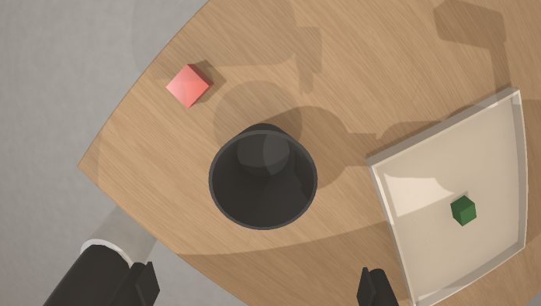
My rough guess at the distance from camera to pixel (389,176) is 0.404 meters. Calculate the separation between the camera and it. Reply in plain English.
Relative to the camera, pixel (389,176) sits at a depth of 0.32 meters.
